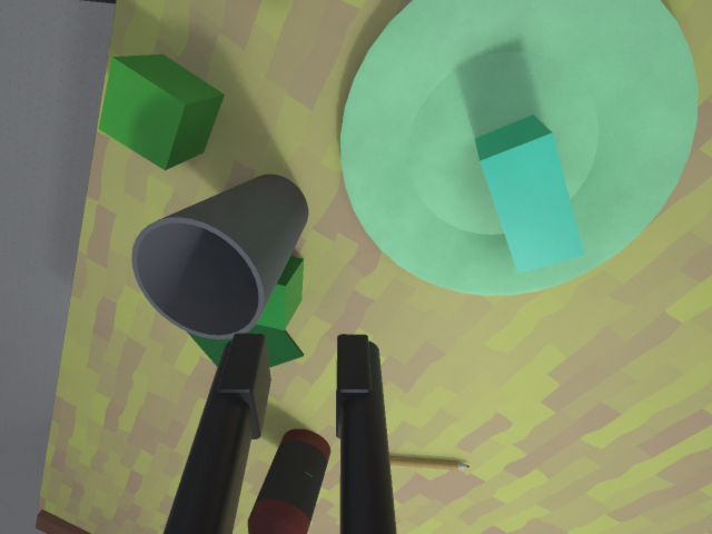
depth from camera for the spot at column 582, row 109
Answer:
I'd say 23.2cm.
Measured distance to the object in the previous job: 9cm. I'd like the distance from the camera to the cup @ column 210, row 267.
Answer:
Approximately 26.8cm.
